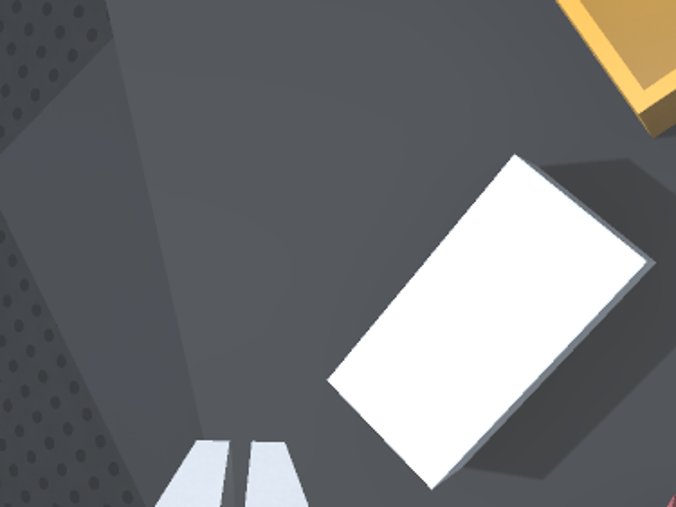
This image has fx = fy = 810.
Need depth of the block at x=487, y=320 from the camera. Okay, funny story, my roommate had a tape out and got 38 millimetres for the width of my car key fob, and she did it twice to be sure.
The block at x=487, y=320 sits about 222 millimetres away.

